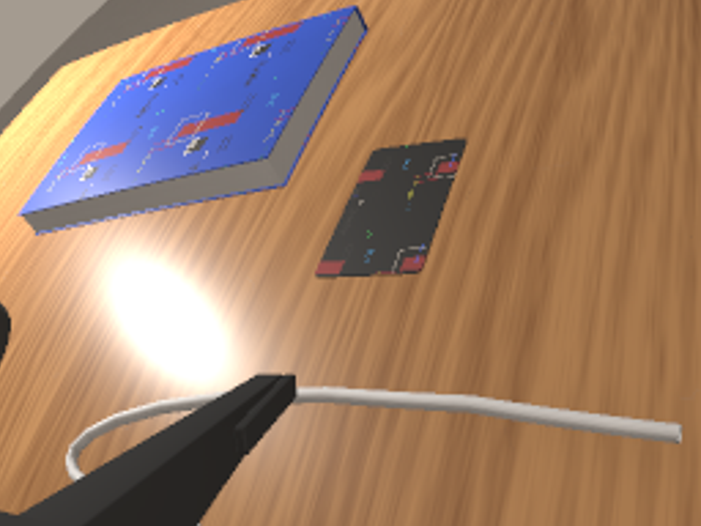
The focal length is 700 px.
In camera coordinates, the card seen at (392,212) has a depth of 319 millimetres.
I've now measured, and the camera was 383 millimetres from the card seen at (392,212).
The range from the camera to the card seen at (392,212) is 383 millimetres.
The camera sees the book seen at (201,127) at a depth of 515 millimetres.
